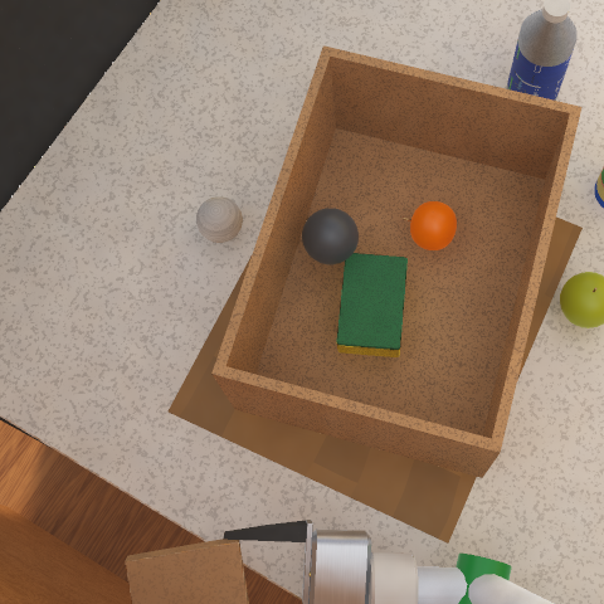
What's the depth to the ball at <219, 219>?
1166 mm
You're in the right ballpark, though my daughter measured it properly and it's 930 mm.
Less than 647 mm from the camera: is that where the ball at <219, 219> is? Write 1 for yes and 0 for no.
0
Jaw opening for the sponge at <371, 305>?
58 mm
